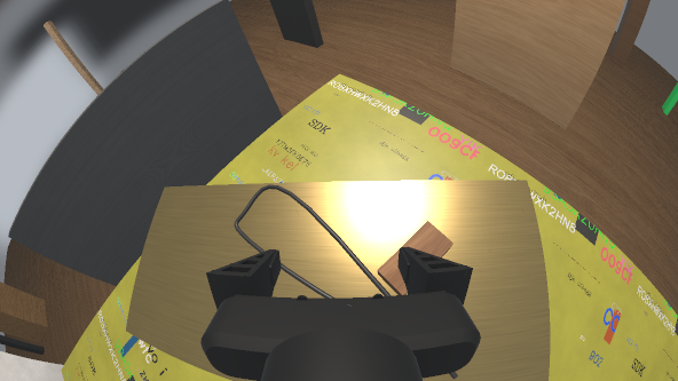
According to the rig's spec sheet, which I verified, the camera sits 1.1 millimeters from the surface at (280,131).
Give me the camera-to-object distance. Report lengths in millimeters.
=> I think there's been a mix-up: it looks like 316 millimeters, not 1.1 millimeters.
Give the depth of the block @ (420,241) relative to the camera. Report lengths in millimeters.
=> Approximately 196 millimeters.
